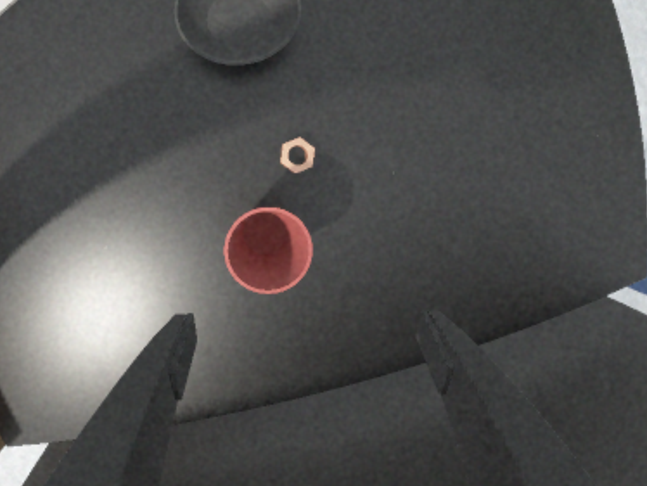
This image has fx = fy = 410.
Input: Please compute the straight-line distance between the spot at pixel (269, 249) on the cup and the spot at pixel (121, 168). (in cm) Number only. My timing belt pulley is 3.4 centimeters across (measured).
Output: 18
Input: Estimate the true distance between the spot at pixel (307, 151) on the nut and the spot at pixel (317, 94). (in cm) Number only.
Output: 7
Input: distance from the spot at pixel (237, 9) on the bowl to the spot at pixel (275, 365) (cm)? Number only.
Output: 40
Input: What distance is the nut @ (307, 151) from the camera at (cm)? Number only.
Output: 41
